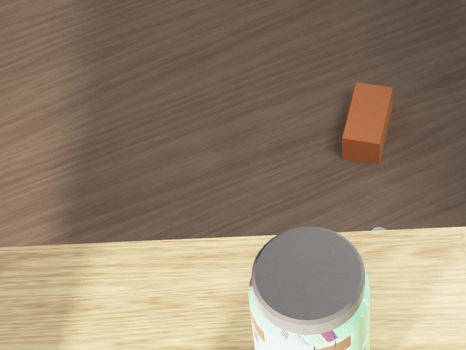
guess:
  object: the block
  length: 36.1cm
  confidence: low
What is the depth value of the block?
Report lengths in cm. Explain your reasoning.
True size ≈ 8.5 cm
Edges: (358, 161), (375, 85)
Size in the image = sqrt((375 - 358)^2 + (161 - 85)^2) = 78 px
Focal length ≈ 1570 px
Distance = focal length * true size / size in the image = 1570 * 8.5 / 78 = 171.1 cm
